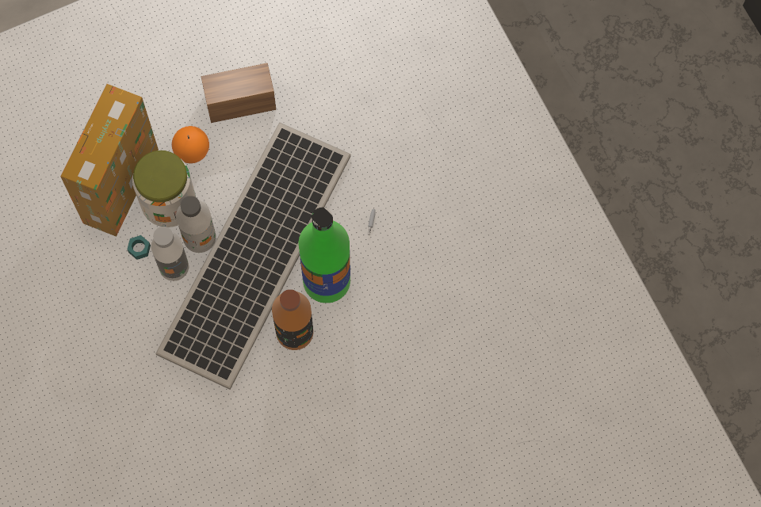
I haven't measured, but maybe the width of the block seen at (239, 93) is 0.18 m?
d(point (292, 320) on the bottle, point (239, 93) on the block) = 0.42 m
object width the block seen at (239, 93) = 0.11 m
